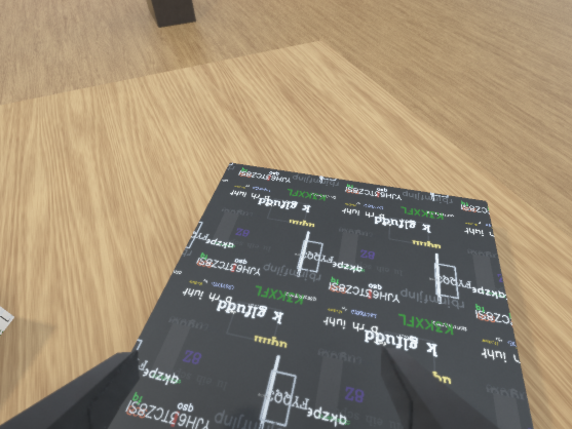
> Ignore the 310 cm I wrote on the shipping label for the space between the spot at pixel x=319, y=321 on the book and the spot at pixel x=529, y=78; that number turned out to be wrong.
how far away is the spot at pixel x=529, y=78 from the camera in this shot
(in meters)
2.236
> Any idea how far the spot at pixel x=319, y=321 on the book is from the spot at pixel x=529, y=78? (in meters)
2.769
